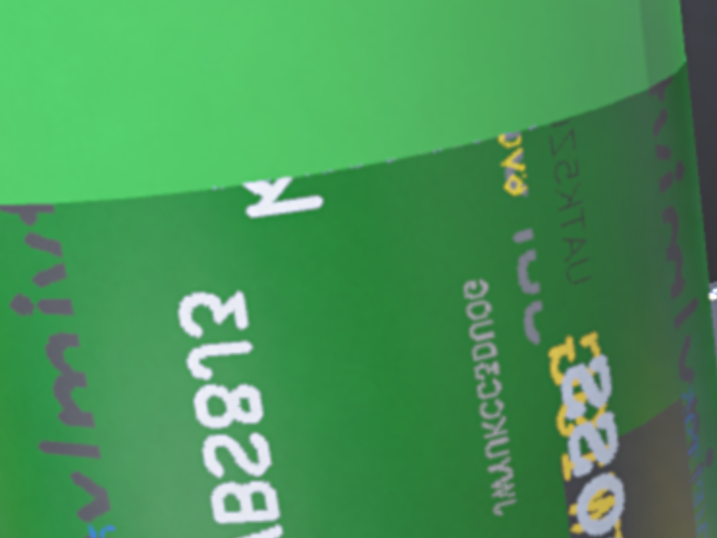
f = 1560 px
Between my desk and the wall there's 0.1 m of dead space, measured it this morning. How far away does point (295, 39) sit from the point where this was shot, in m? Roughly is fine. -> ~0.13 m
